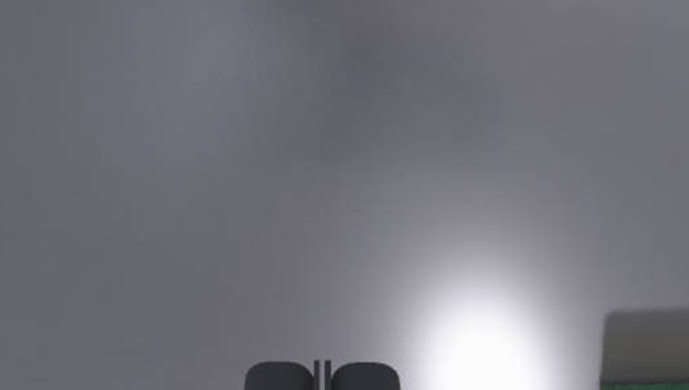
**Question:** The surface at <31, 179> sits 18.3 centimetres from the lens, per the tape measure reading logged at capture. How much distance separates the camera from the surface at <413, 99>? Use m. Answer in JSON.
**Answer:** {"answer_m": 0.164}

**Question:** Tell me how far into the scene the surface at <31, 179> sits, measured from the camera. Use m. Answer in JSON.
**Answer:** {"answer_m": 0.183}

